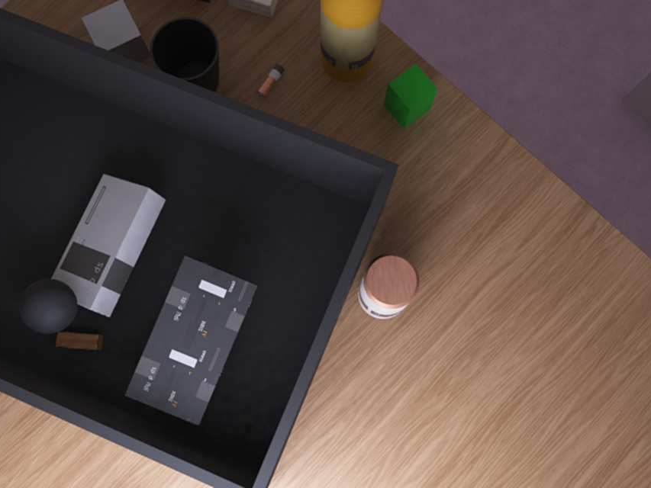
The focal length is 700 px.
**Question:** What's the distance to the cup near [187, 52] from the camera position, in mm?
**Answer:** about 979 mm

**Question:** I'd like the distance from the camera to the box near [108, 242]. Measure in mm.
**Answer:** about 886 mm

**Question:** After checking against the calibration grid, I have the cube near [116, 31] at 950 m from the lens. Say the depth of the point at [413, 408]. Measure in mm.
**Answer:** about 908 mm

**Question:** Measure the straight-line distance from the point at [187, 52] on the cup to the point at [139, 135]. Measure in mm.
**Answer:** about 134 mm

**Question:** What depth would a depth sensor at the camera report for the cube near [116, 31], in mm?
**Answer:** I think there's been a mix-up: it looks like 948 mm, not 950 m.

